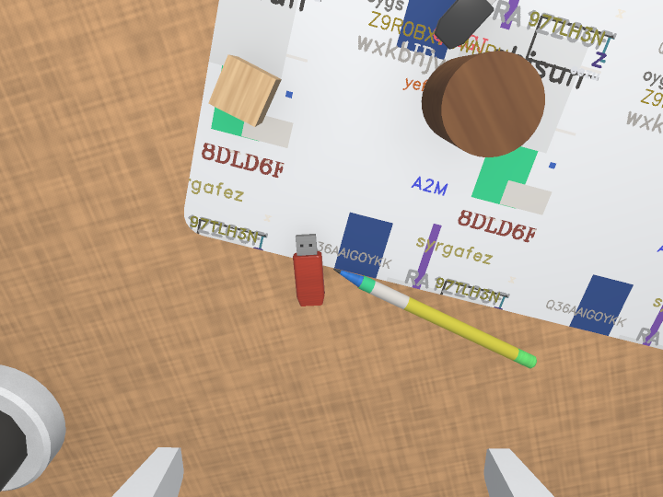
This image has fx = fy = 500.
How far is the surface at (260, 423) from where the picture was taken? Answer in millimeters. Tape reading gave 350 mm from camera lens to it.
350 mm
